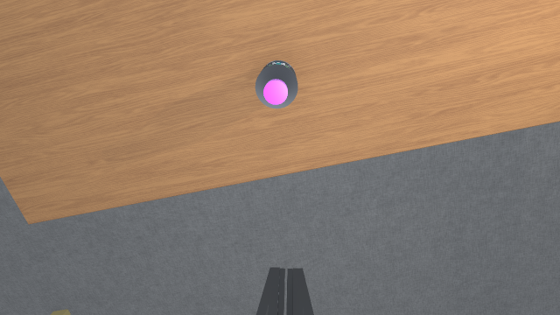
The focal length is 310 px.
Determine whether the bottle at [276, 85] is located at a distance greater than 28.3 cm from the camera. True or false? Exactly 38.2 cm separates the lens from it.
true

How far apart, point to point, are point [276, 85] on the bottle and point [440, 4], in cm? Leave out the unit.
29.6

